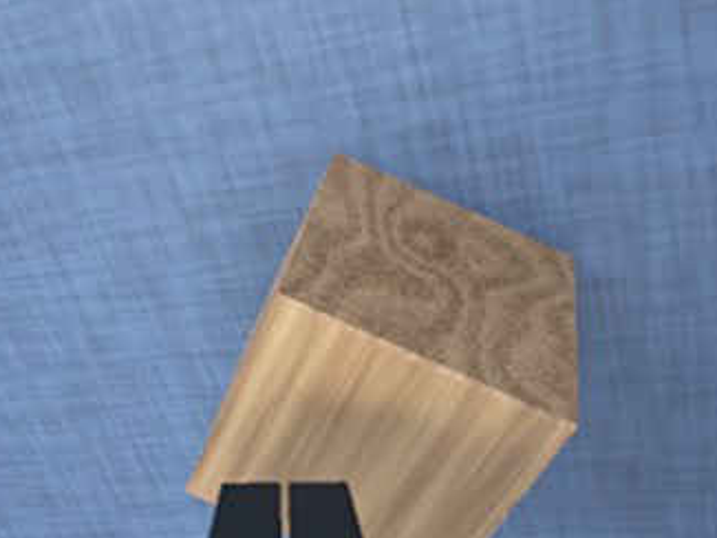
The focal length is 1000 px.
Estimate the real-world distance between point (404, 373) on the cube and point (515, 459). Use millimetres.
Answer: ~15 millimeters
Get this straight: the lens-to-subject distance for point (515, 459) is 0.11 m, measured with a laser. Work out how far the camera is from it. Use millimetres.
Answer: 110 millimeters
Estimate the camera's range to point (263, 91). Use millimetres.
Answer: ~128 millimeters
